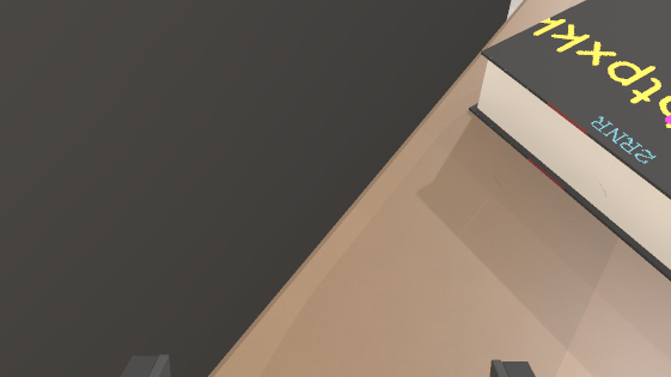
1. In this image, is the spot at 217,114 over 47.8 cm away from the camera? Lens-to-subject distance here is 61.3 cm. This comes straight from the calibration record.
yes
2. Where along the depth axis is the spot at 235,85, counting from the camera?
61.7 cm
